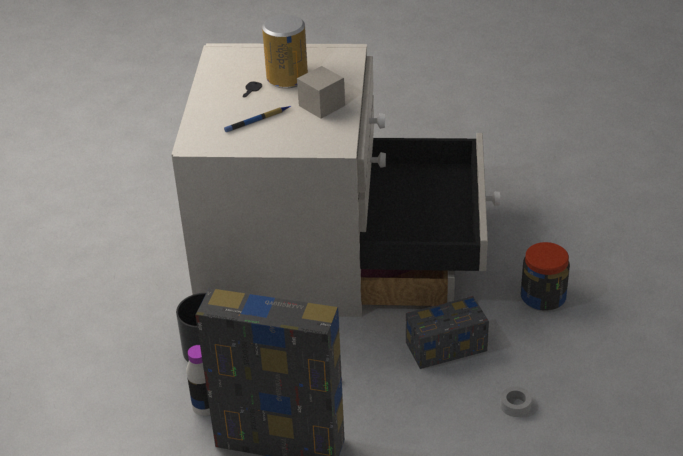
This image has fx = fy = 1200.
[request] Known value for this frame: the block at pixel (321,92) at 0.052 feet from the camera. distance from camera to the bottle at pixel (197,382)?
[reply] 6 feet.
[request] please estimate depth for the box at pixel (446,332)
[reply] 7 feet.
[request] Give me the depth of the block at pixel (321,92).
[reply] It looks closer to 7 feet, so I'd double-check that 0.052 feet.
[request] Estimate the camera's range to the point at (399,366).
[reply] 7 feet.
